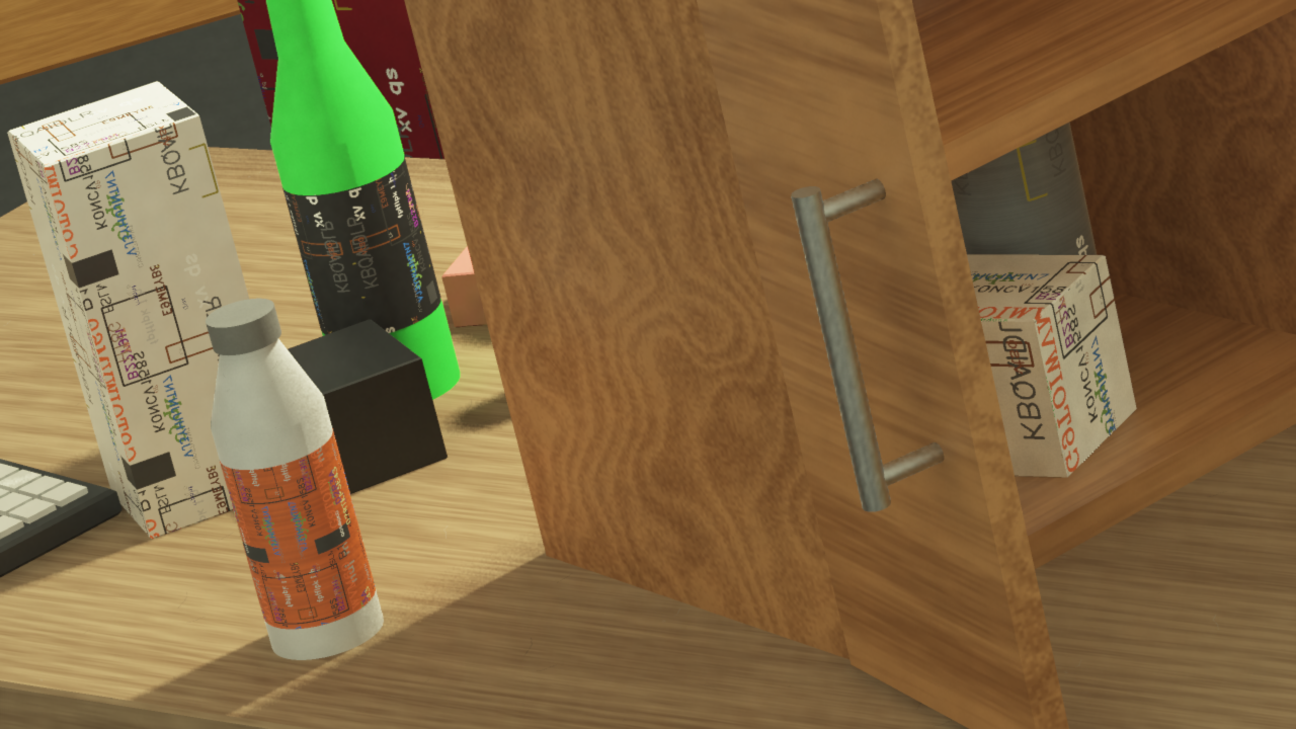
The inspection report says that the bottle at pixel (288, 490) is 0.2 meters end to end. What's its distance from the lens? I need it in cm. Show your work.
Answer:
Real span = 20.0 cm (as stated)
Opposite edges: (237, 301), (333, 654)
Span in the image = √((333 - 237)² + (654 - 301)²) = 366 px
Focal length ≈ 4950 px
Distance from the camera = focal length · real span / span in the image = 4950 · 20.0 / 366 = 270.5 cm
